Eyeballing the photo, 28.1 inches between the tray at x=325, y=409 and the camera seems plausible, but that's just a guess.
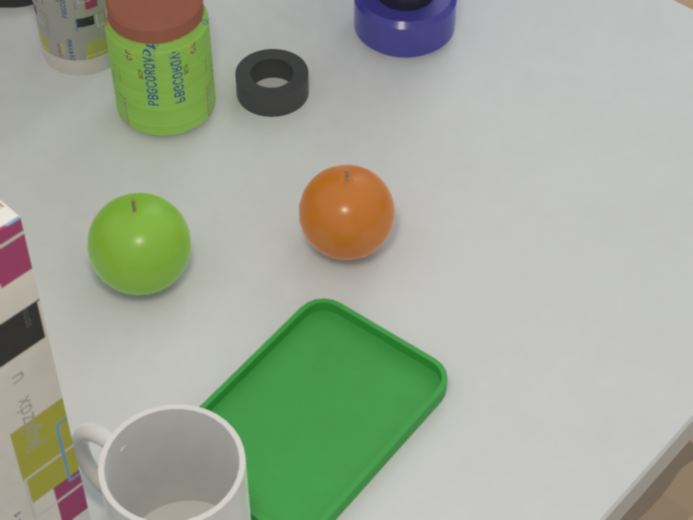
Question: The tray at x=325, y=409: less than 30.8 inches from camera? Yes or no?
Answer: no

